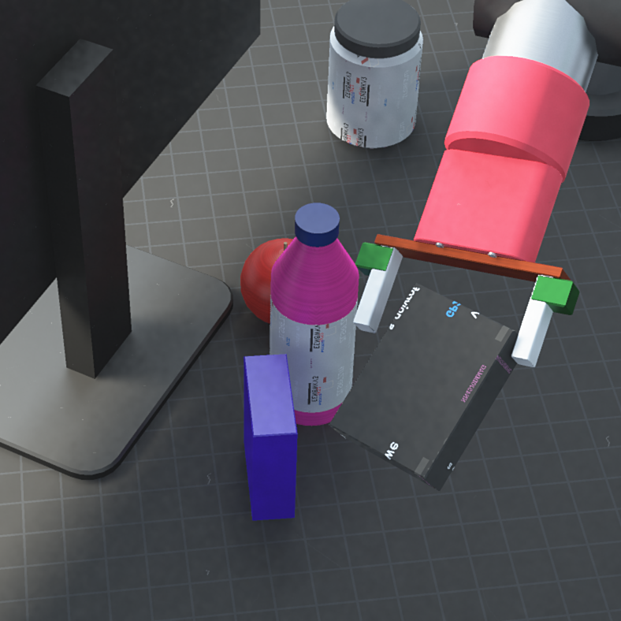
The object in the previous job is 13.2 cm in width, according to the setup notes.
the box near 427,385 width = 7.4 cm
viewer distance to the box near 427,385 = 100.7 cm
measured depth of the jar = 145.3 cm
